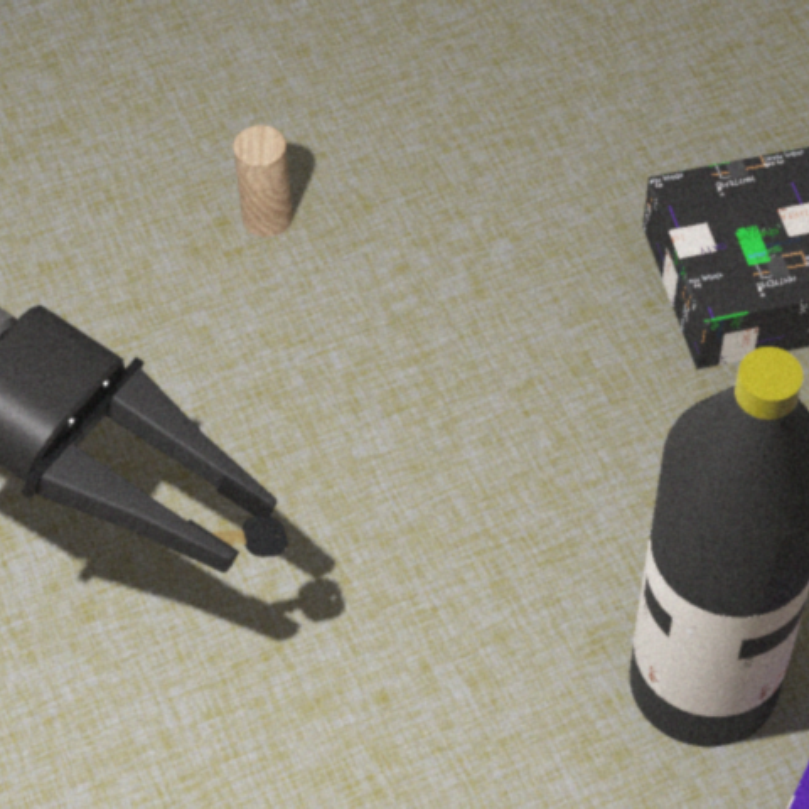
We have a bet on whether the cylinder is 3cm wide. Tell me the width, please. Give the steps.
Depth ≈ 140.6 cm
Endpoints: (237, 184), (287, 178)
Span in the image = √((287 - 237)² + (184 - 178)²) = 50 px
Focal length ≈ 2200 px
True span = depth · span in the image / focal length = 140.6 · 50 / 2200 = 3.2 cm
